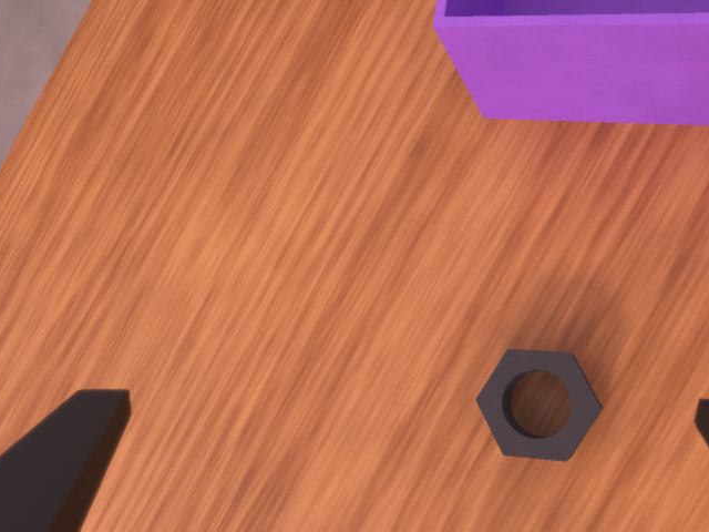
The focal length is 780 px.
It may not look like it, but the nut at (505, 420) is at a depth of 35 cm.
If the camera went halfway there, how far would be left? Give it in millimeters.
175
